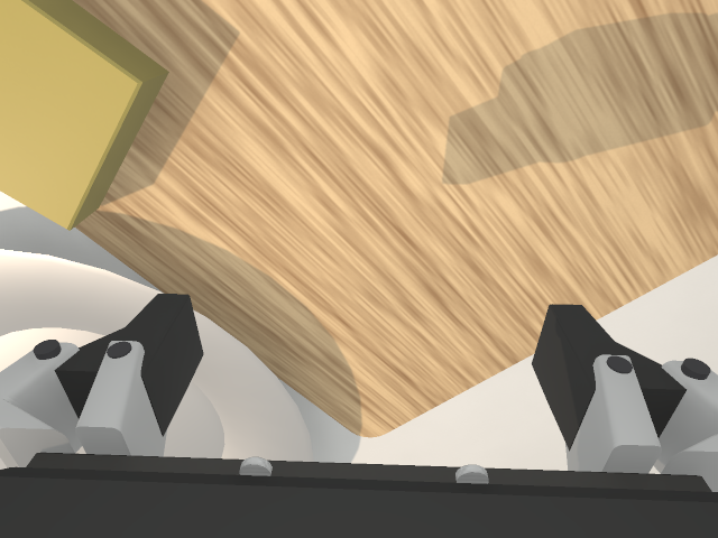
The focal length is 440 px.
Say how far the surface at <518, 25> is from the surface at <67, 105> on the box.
13.2 centimetres.
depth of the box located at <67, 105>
12.6 centimetres.
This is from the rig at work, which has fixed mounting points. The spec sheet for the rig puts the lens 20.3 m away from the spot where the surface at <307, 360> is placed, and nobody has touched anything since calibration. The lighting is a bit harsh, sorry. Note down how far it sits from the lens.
About 20.3 centimetres, going by the photo. Is 20.3 m a typo?
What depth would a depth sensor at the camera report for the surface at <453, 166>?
15.2 centimetres.
